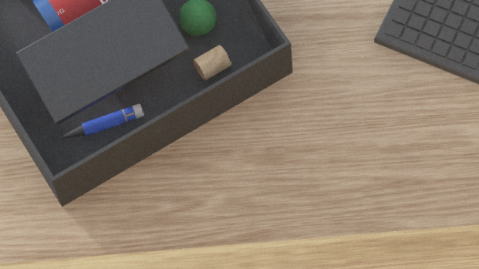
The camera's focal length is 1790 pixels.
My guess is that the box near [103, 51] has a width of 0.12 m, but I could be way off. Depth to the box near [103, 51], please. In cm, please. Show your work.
Physical size: about 9.0 cm
Edges: (83, 15), (123, 87)
Size in pixels = sqrt((123 - 83)^2 + (87 - 15)^2) = 82 px
Depth = focal length * physical size / size in pixels = 1790 * 9.0 / 82 = 196.5 cm
